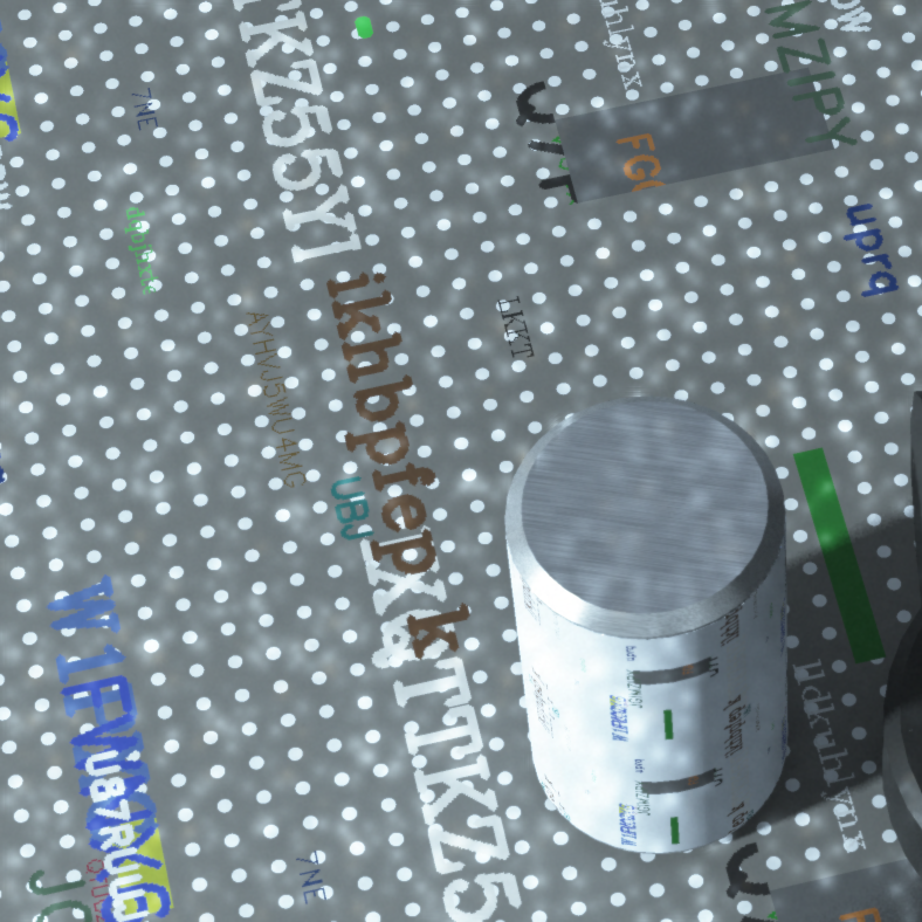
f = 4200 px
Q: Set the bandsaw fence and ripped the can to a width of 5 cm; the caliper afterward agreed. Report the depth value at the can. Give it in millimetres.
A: 756 millimeters
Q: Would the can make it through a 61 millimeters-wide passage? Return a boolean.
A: true
